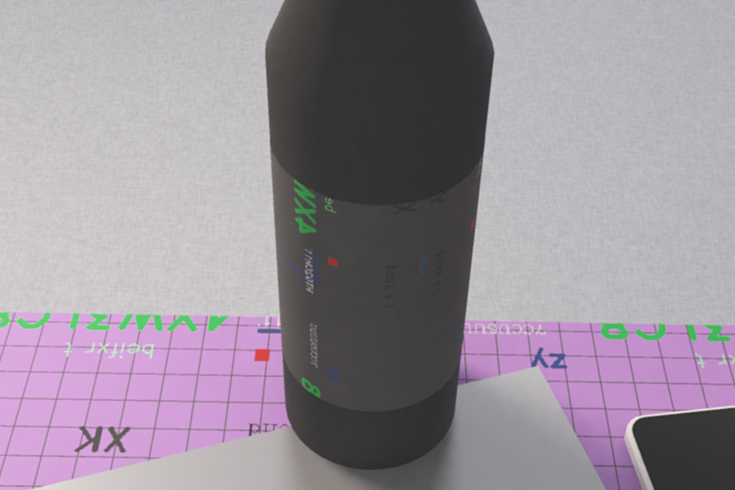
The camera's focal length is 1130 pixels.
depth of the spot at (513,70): 229.8 cm
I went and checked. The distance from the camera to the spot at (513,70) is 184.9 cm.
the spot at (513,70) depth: 184.9 cm
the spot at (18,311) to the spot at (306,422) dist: 115.3 cm
